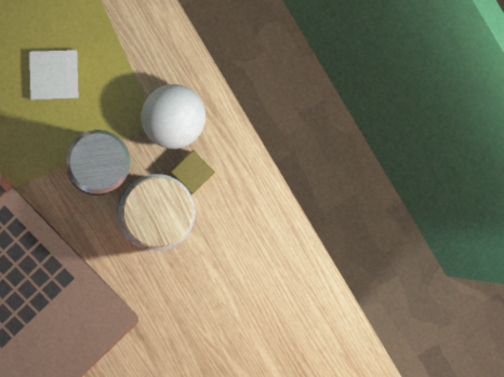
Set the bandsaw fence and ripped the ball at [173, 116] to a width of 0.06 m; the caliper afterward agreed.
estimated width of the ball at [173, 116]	0.06 m
